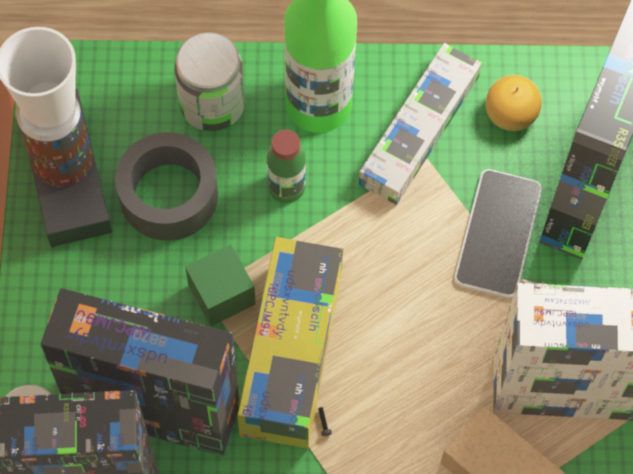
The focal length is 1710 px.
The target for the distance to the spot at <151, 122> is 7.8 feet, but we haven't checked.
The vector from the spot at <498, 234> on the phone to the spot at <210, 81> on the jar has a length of 1.2 feet.
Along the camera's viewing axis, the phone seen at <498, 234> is 6.2 feet out.
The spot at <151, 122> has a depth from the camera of 6.4 feet.
